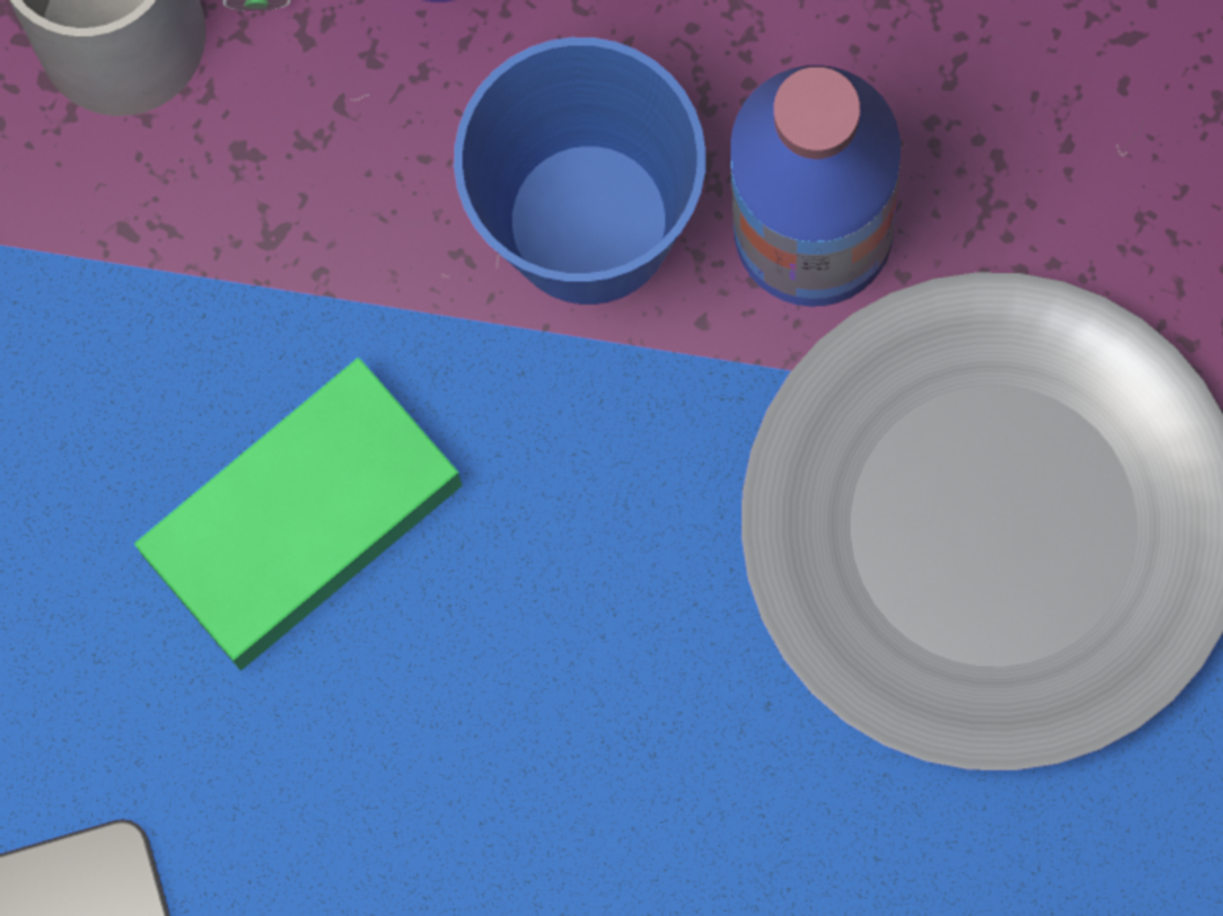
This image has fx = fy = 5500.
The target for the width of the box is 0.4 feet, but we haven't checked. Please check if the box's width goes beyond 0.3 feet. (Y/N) N
